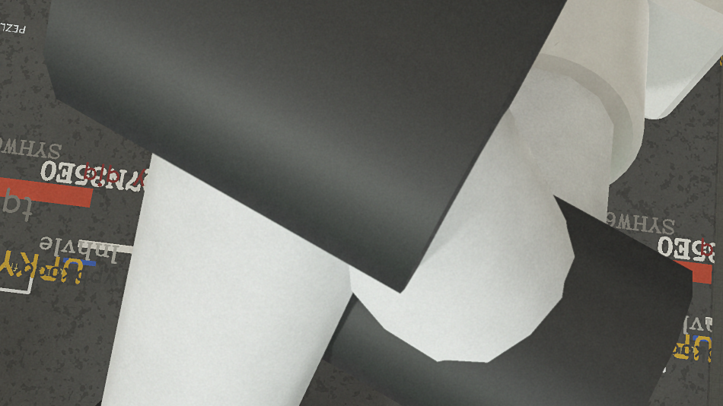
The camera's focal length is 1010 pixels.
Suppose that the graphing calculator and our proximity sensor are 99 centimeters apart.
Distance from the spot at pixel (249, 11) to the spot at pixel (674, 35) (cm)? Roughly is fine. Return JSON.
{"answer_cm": 23}
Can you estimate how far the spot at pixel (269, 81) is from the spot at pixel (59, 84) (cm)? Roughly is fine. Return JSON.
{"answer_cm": 5}
